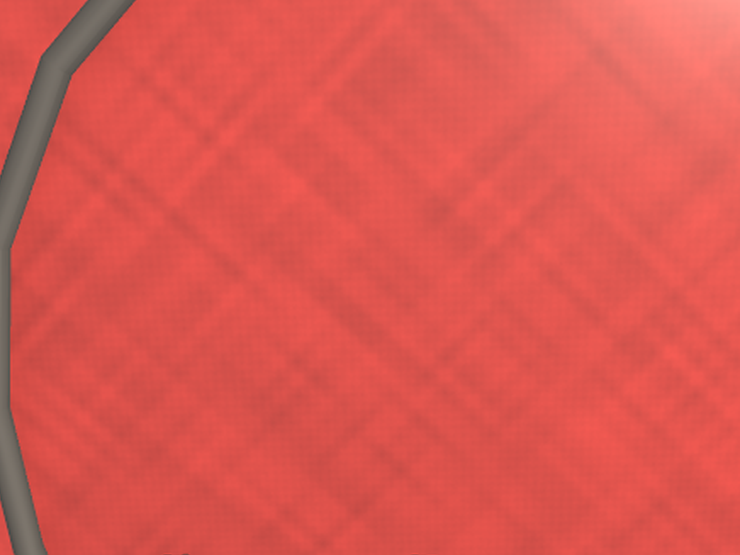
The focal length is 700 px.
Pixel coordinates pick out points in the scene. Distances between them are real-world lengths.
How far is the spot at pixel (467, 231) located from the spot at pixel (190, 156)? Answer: About 54 mm
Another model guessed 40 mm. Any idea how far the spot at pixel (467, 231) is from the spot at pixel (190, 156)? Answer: About 54 mm
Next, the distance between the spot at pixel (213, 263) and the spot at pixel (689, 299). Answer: About 93 mm
